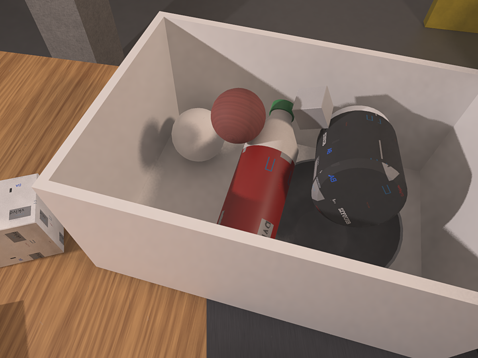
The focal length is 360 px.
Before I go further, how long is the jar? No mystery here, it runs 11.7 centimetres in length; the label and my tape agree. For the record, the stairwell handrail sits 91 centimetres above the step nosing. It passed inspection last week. It's 11.7 centimetres long.
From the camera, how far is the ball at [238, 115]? The depth is 30.1 centimetres.
